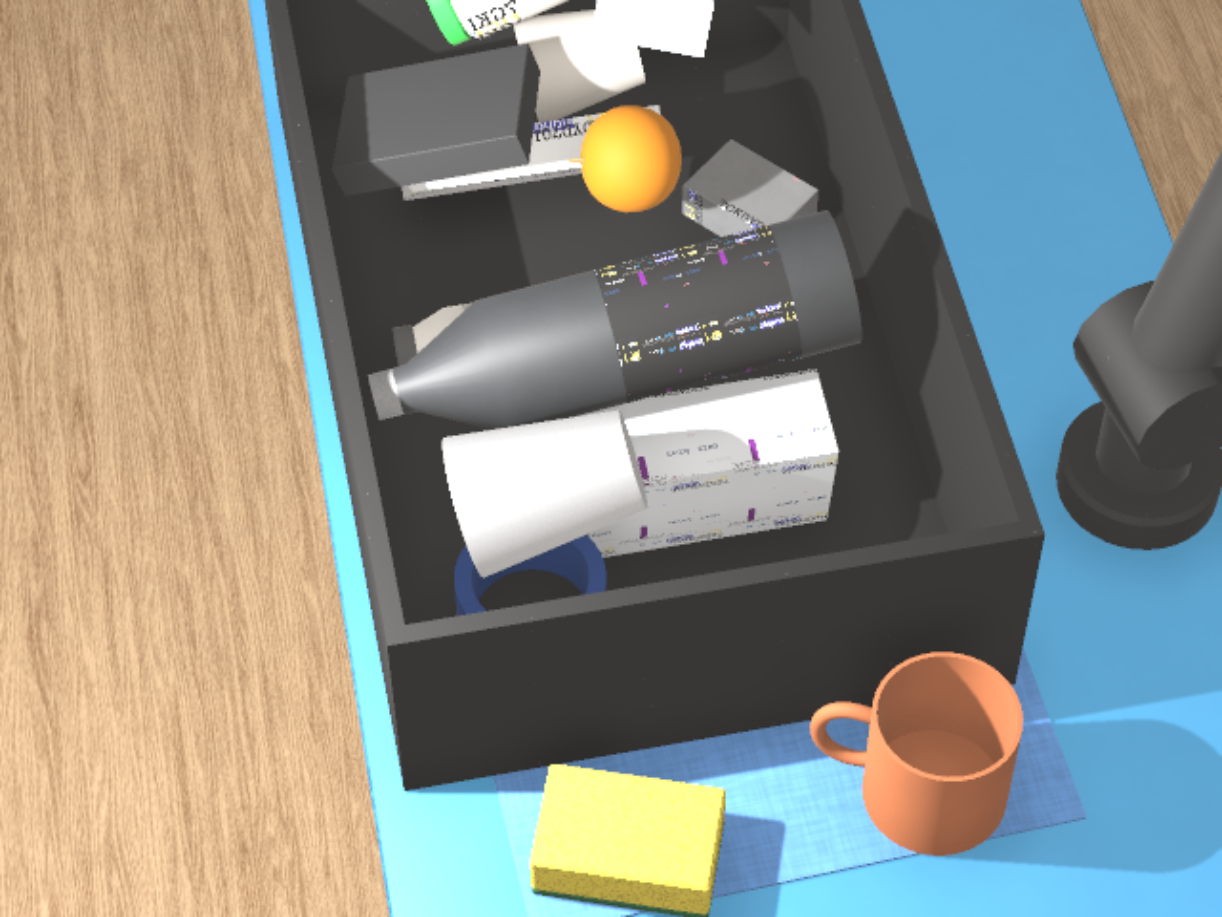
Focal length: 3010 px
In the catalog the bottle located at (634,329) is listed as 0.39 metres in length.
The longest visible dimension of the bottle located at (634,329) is 0.39 metres.
